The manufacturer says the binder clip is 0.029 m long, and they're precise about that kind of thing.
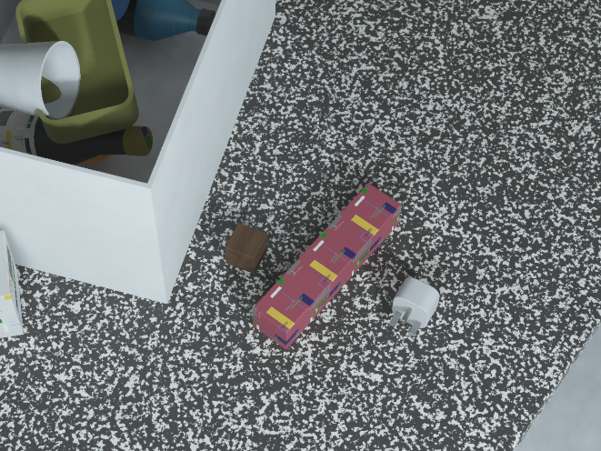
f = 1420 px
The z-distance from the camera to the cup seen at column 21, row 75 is 1.4 m.
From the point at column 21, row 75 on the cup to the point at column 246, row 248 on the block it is 0.3 m.
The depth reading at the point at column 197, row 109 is 1.4 m.
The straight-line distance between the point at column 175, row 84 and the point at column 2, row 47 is 0.3 m.
